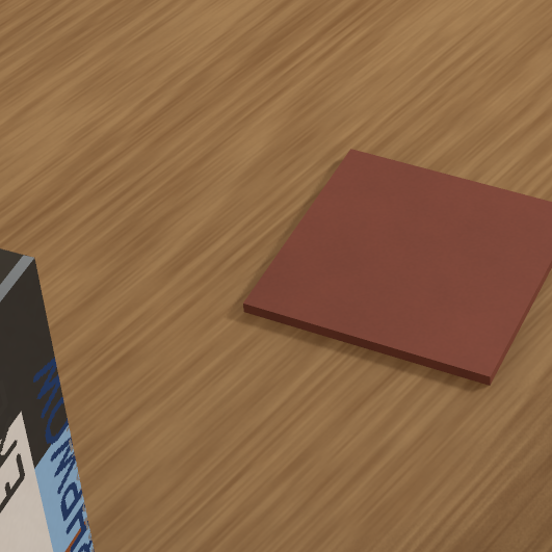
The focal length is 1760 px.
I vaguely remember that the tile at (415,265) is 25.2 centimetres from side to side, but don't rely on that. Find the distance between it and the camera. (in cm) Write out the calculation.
True span ≈ 5.7 cm
Endpoints: (298, 226), (536, 297)
Span in the image = √((536 − 298)² + (297 − 226)²) = 248 px
Distance = focal length × true span ÷ span in the image = 1760 × 5.7 ÷ 248 = 40.5 cm
